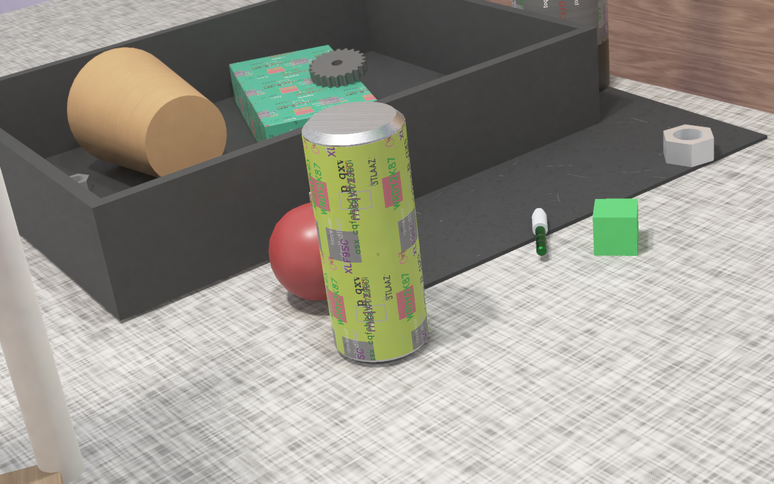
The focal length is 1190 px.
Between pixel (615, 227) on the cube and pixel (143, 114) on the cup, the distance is 0.33 m.
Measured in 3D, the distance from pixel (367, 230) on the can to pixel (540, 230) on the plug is 0.17 m.
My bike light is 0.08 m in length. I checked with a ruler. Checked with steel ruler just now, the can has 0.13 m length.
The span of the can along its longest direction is 0.13 m.
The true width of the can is 0.05 m.
